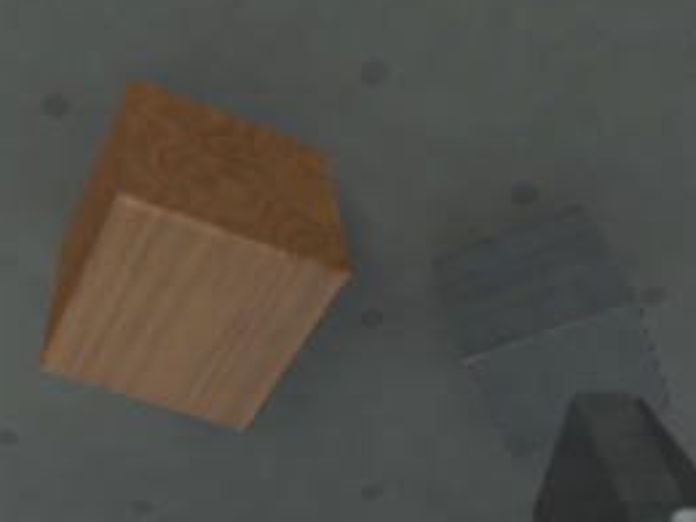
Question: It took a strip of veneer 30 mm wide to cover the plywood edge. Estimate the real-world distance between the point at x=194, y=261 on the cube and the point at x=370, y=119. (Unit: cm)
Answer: 5.4 cm

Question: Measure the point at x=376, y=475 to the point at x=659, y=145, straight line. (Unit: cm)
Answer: 10.8 cm

